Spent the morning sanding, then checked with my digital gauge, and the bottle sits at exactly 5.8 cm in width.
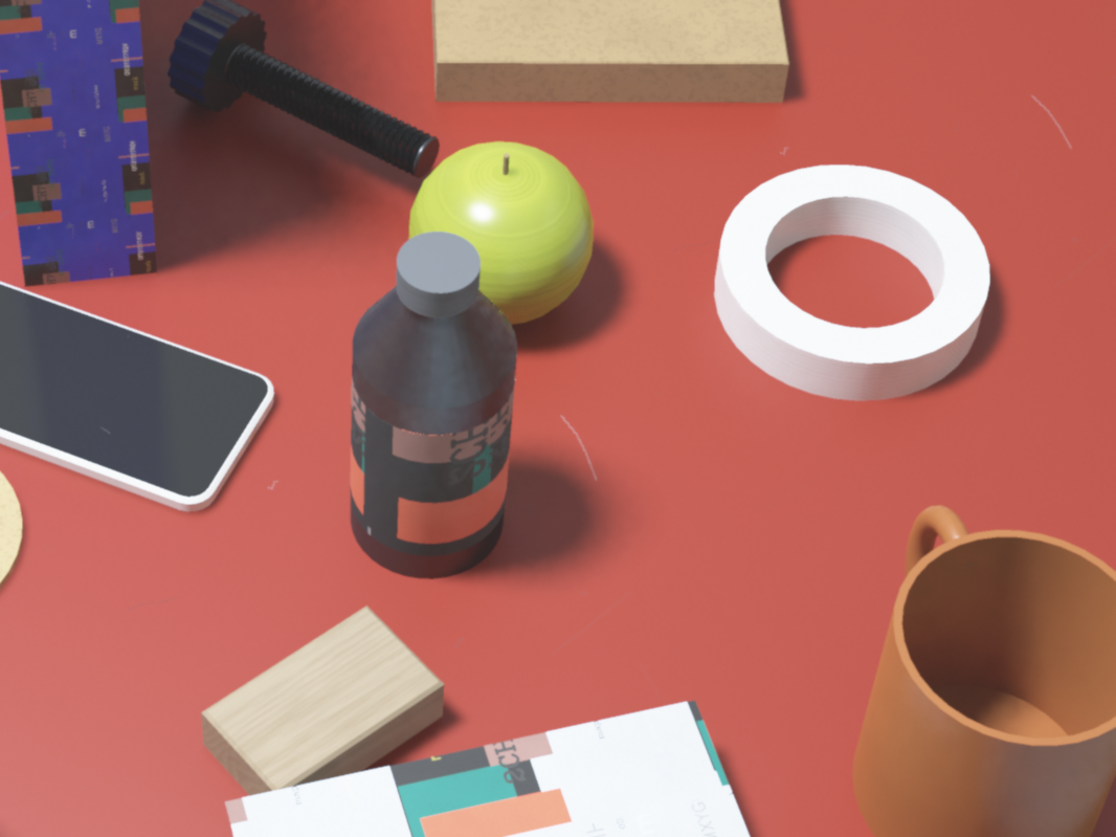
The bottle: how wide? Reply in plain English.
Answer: The true width of the bottle is 5.8 cm.
